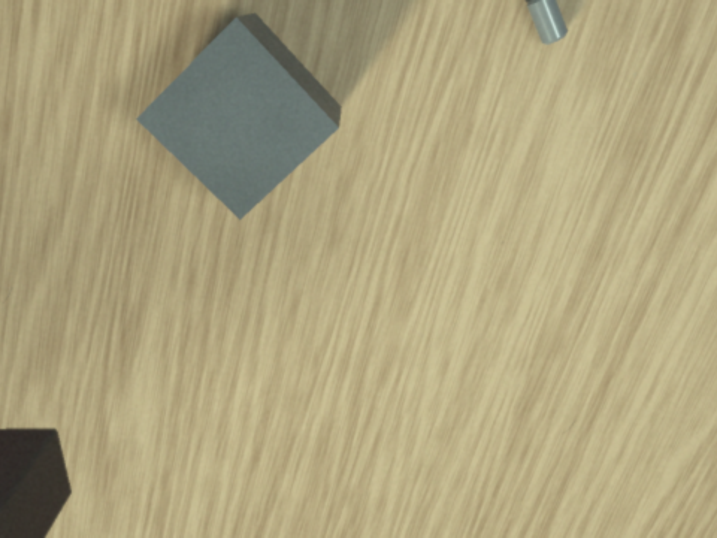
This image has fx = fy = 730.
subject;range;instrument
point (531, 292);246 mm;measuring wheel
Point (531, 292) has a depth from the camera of 246 mm.
